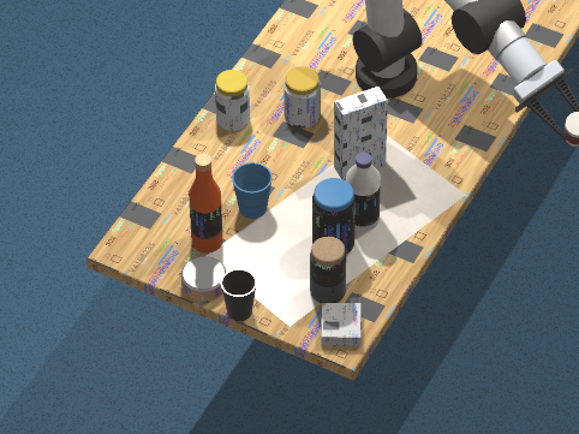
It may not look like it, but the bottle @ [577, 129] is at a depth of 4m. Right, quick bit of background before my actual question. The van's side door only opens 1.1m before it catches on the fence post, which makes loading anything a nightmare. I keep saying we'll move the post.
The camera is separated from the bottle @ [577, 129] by 4m.
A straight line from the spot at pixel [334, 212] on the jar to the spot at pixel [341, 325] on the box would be 0.2m long.
